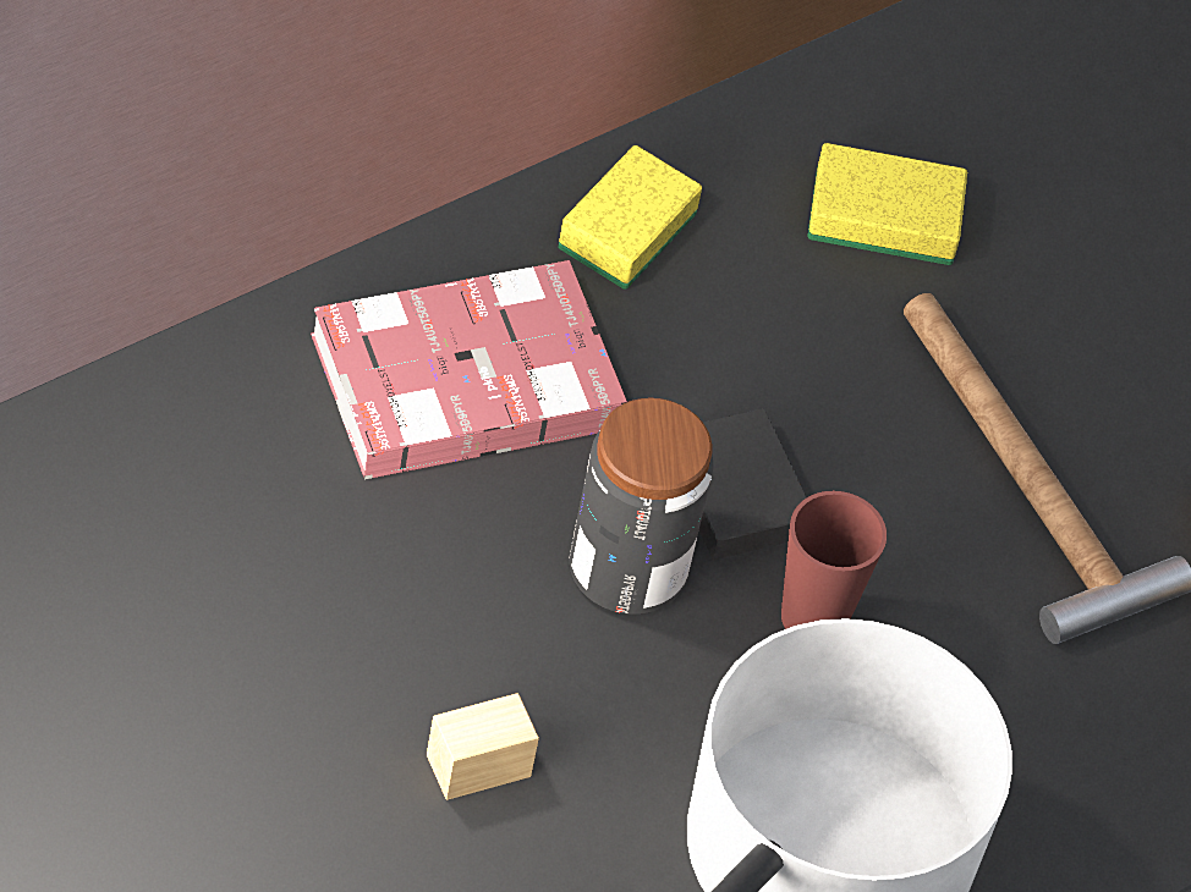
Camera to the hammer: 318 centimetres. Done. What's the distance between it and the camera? 318 centimetres.
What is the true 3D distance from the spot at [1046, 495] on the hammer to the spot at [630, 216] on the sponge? It comes to 32 centimetres.
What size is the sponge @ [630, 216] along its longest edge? 9 centimetres.
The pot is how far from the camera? The camera is 305 centimetres from the pot.
